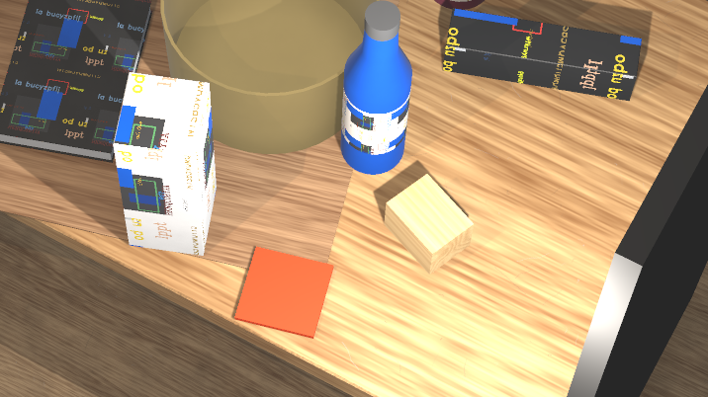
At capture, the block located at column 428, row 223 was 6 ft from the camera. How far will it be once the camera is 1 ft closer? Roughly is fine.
5 ft
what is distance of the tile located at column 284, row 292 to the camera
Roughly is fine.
6 ft
